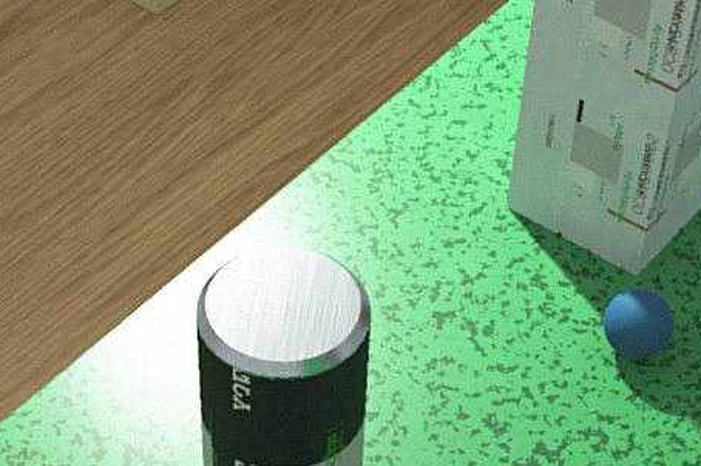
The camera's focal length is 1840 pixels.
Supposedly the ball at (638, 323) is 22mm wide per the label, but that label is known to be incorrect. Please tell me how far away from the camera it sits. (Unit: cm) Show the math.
Actual span ≈ 3.0 cm
Edge pixels: (604, 323), (673, 323)
Span in pixels = 673 − 604 = 69 px
Distance = focal length × actual span / span in pixels = 1840 × 3.0 / 69 = 80.0 cm
